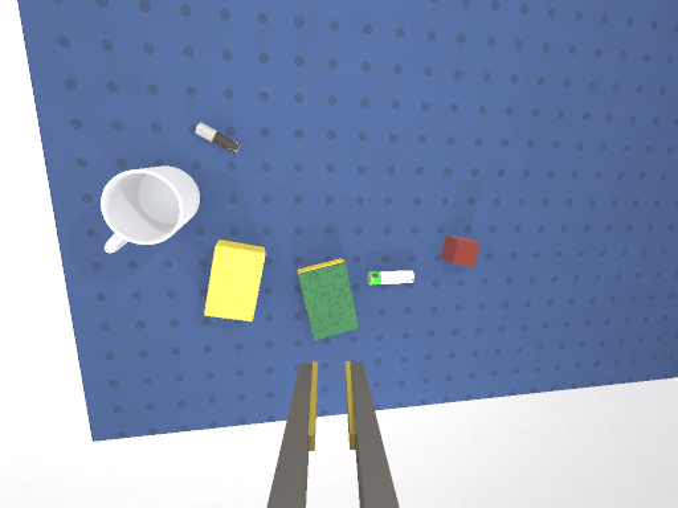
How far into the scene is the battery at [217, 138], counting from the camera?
Around 42.9 centimetres.
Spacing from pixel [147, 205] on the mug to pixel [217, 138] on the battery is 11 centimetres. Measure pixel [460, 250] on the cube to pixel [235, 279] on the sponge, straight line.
28.1 centimetres
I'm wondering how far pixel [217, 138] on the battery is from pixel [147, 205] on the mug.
According to the information above, 11 centimetres.
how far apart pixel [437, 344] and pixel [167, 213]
40.4 centimetres
